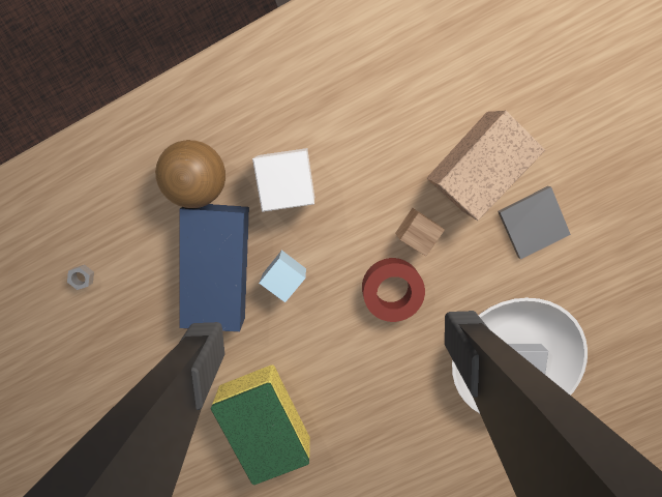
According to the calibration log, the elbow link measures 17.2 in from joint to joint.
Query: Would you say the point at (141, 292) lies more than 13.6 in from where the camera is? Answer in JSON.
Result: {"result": true}
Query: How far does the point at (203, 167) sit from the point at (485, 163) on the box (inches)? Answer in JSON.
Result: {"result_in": 8.9}
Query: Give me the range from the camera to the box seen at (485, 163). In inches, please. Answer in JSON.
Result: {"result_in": 15.5}
